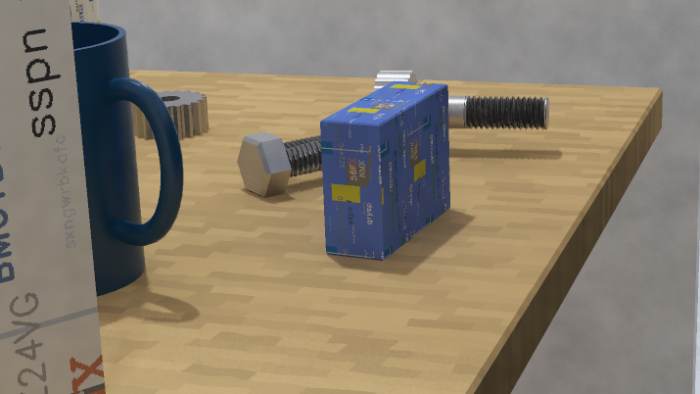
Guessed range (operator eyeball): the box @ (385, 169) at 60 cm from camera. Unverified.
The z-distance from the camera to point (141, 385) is 57 cm.
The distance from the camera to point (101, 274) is 67 cm.
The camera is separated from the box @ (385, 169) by 69 cm.
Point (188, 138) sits 93 cm from the camera.
